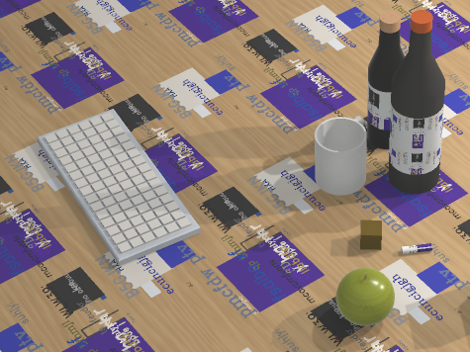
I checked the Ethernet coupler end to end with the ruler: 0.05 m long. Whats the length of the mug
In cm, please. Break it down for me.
Depth: about 221.3 cm
Opposite edges: (340, 117), (340, 195)
Size in the image = 195 - 117 = 78 px
Focal length: about 1500 px
Real size = depth * size in the image / focal length = 221.3 * 78 / 1500 = 11.5 cm
